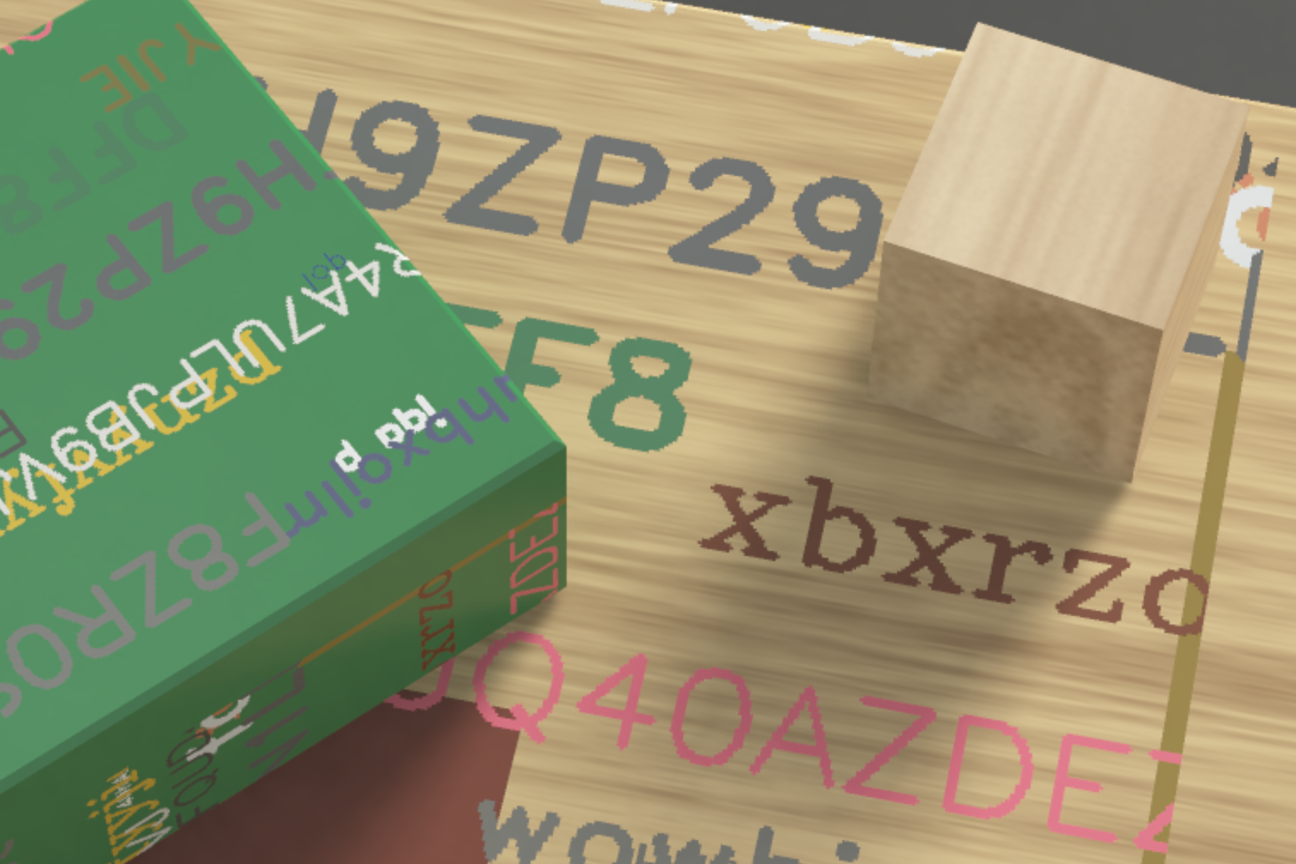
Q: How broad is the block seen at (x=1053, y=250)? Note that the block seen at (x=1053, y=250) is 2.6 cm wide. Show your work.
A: True size = 2.6 cm (given)
There's nothing to calculate: the width is 2.6 cm.
